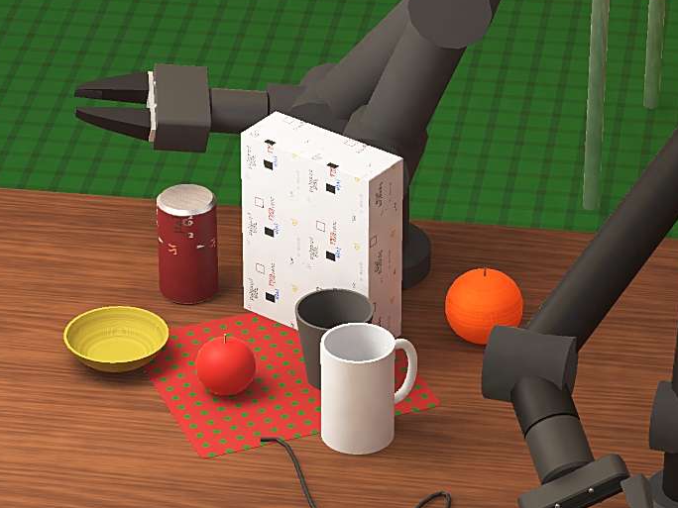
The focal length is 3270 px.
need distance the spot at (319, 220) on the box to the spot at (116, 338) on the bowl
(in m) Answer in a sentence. Between the spot at (319, 220) on the box and the spot at (116, 338) on the bowl, the distance is 0.27 m.
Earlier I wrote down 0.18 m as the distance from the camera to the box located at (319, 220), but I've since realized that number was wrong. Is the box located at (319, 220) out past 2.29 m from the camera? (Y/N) Y
